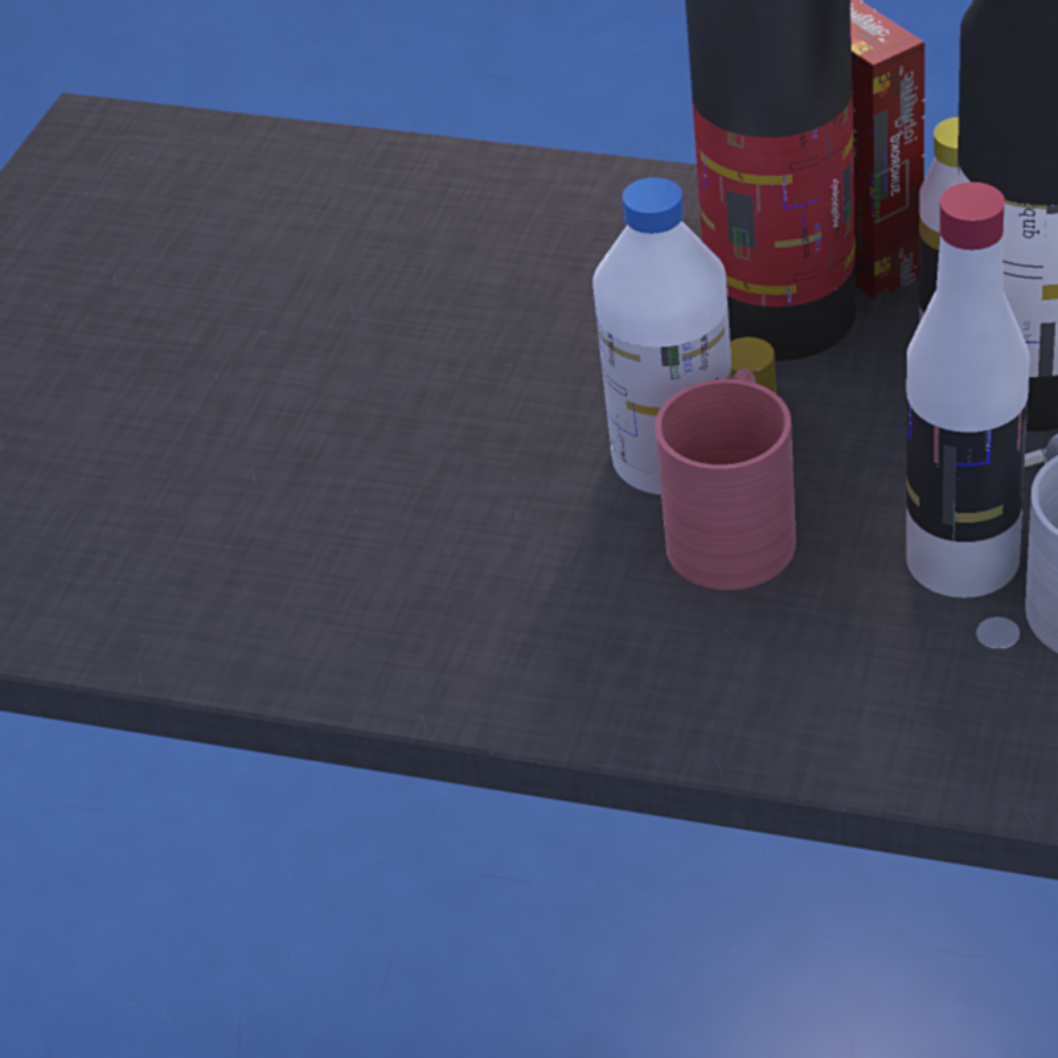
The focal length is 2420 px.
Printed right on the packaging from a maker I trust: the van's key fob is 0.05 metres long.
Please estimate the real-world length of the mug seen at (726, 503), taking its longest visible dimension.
Around 0.11 metres long.
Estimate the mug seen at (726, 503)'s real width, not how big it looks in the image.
I'd say 0.07 metres.
